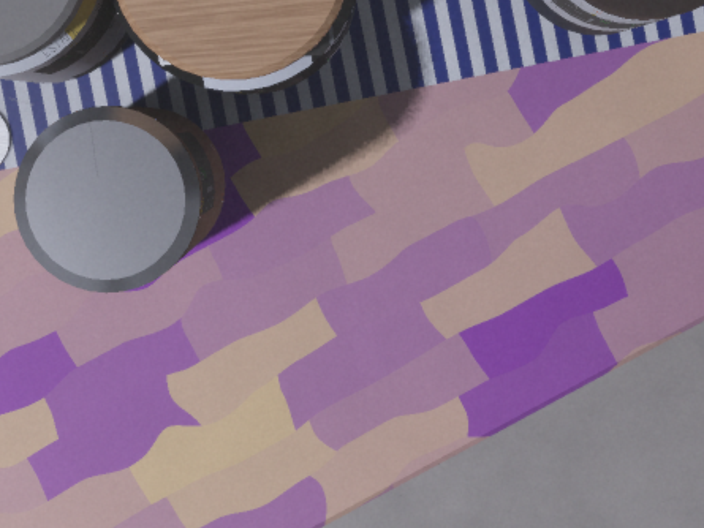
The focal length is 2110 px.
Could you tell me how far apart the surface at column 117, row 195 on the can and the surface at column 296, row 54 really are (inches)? 2.5
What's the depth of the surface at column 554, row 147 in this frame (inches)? 28.6
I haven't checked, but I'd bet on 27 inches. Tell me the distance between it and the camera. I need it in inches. 28.6
